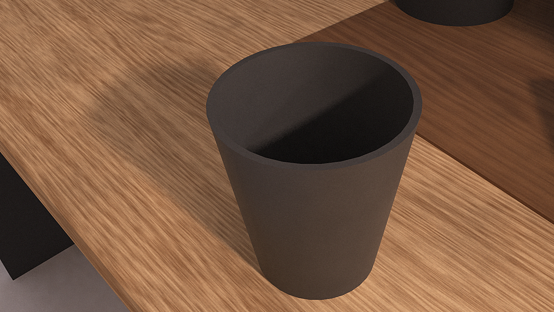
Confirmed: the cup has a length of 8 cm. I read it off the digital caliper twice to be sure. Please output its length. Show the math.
Physical size ≈ 8.0 cm (from the question)
No estimate is needed, so the answer is 8.0 cm.
